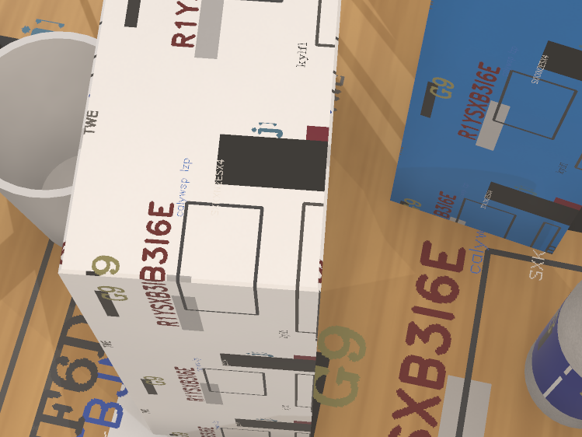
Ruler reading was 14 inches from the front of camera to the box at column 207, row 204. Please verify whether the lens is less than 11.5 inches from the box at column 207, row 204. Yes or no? no
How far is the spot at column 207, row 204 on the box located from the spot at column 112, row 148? 1.5 inches
